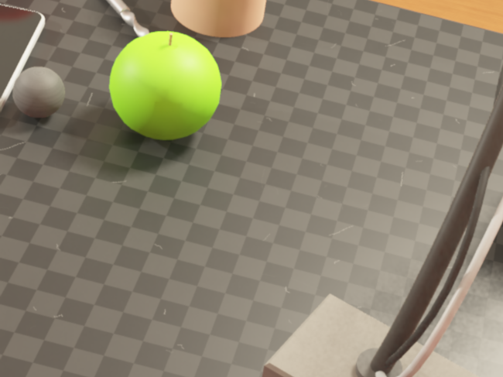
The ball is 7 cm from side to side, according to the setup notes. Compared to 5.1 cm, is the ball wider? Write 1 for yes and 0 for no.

1

